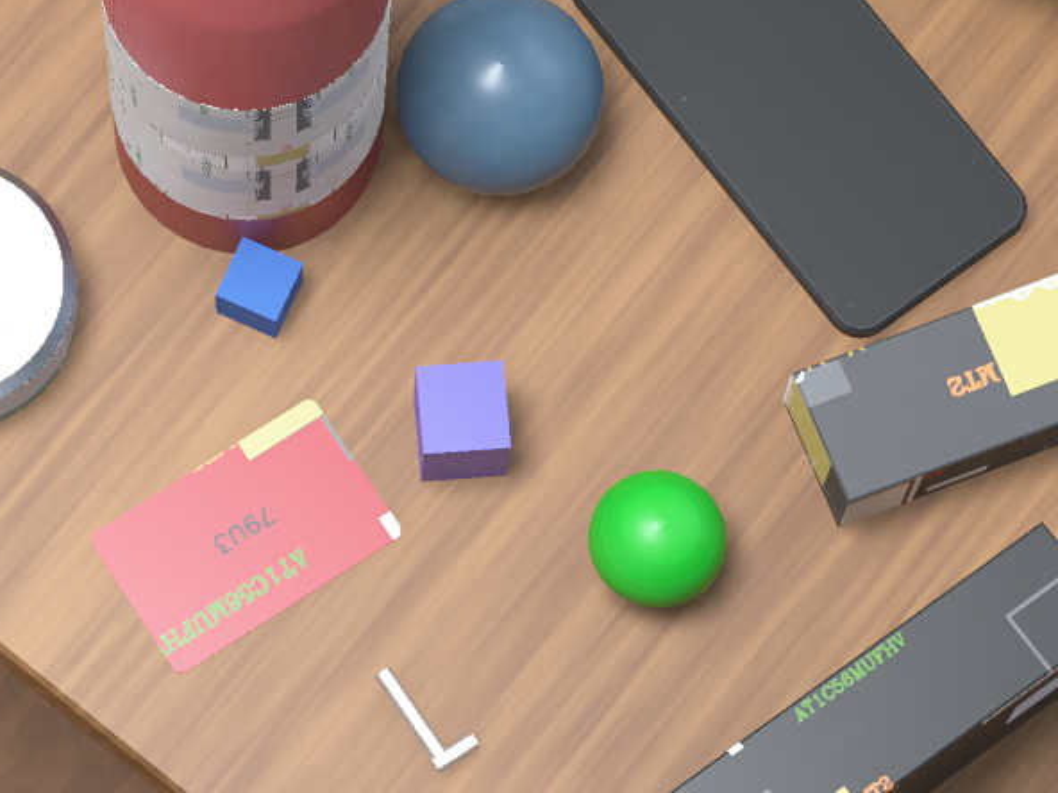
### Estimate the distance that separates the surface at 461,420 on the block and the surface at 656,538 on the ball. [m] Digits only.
0.07

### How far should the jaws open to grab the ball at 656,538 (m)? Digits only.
0.04

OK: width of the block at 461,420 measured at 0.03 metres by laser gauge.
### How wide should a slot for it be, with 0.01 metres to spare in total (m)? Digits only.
0.04

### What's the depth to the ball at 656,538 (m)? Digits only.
1.83

